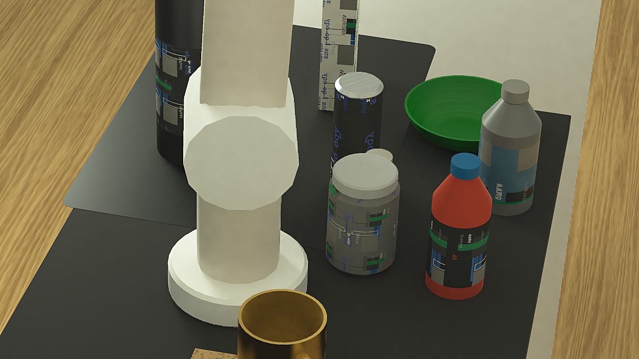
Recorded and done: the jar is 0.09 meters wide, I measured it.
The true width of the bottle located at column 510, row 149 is 0.08 meters.
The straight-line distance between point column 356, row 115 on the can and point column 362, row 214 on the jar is 0.19 meters.
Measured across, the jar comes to 0.09 meters.
